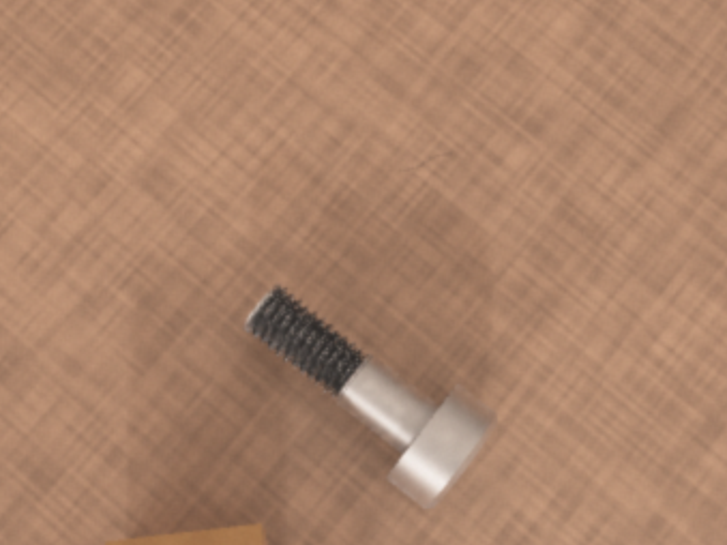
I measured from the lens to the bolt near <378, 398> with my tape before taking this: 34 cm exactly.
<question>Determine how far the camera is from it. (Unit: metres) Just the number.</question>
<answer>0.34</answer>
